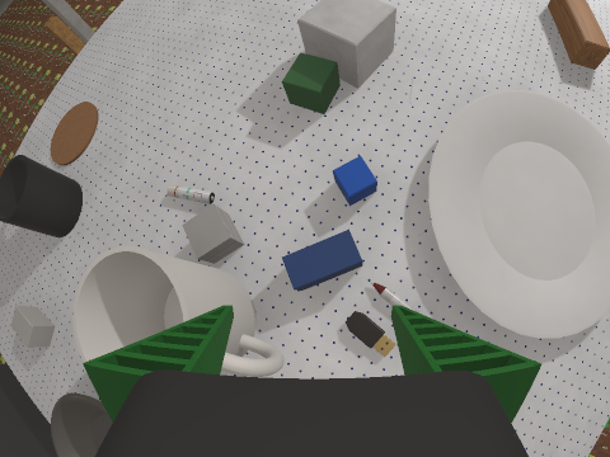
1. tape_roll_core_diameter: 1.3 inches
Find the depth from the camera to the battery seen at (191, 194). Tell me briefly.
10.5 inches from the camera.
